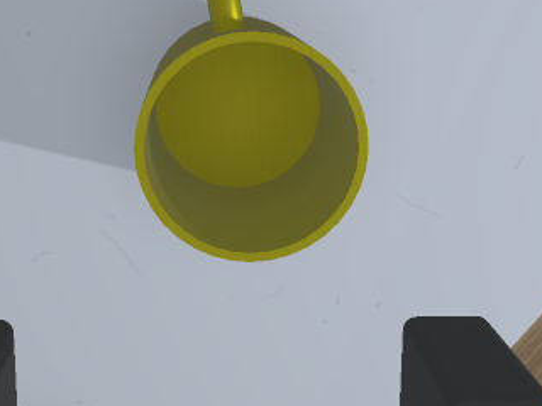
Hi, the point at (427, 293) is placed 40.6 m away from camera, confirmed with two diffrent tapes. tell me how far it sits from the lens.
40.6 m can't be right. It looks like about 40.6 cm.
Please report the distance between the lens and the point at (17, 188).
roughly 38 cm
